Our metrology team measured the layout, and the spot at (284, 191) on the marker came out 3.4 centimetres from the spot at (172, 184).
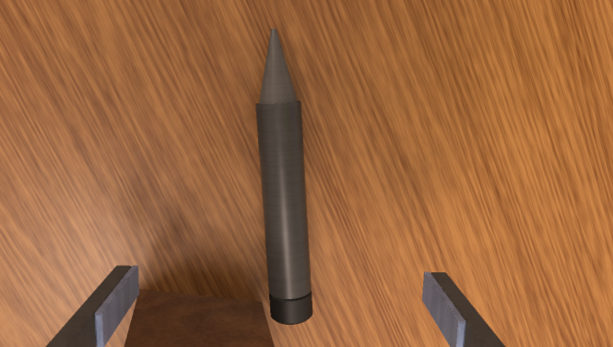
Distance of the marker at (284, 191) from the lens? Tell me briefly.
The marker at (284, 191) is at a depth of 14.7 centimetres.

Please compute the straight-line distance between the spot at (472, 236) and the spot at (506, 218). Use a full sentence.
Measured in 3D, the distance from the spot at (472, 236) to the spot at (506, 218) is 1.3 centimetres.

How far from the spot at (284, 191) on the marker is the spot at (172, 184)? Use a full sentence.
The Euclidean distance from the spot at (284, 191) on the marker to the spot at (172, 184) measures 3.4 centimetres.

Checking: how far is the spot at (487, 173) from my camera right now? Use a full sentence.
The camera sees the spot at (487, 173) at a depth of 17.3 centimetres.

